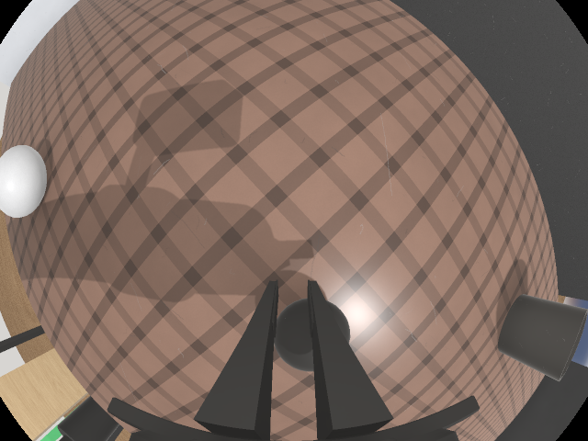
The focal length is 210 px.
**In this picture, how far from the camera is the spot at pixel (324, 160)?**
about 12.1cm

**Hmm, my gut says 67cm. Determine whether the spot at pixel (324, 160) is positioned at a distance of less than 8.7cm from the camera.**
no

